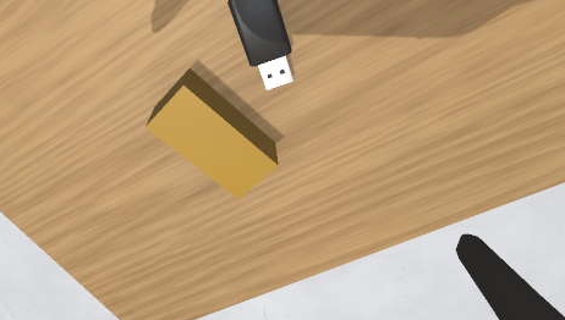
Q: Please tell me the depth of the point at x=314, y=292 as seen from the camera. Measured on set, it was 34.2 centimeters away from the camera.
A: 34.2 centimeters
